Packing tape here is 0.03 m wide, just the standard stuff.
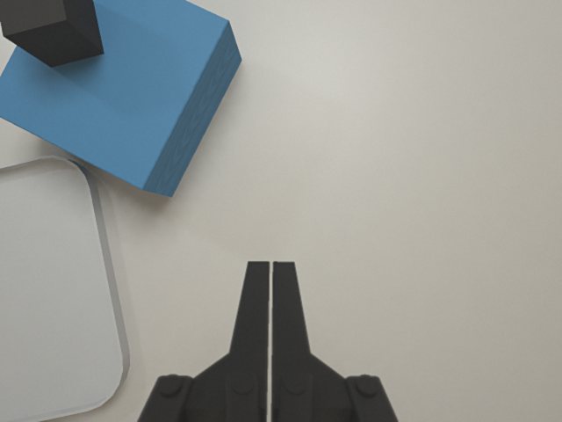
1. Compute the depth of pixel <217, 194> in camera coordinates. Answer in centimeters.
27.5 cm.
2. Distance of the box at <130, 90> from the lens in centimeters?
22.6 cm.
